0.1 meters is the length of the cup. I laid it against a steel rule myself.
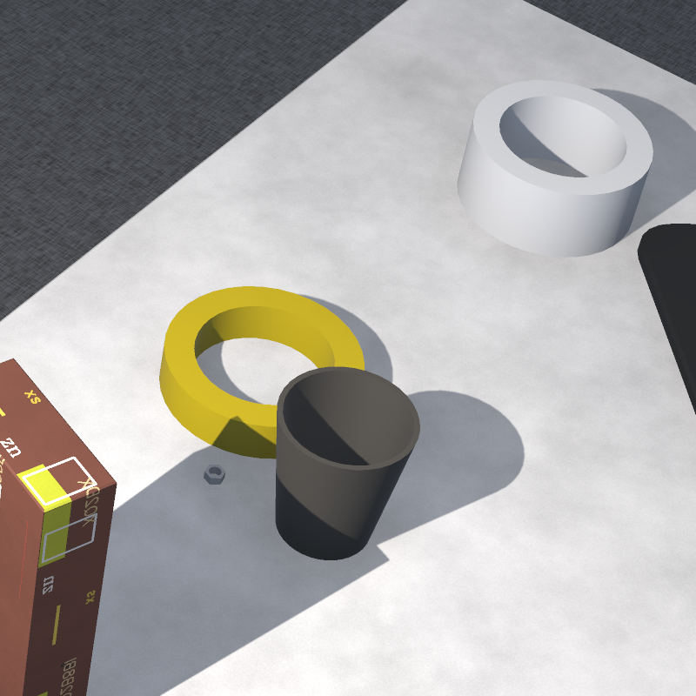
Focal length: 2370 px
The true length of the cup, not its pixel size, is 0.1 meters.
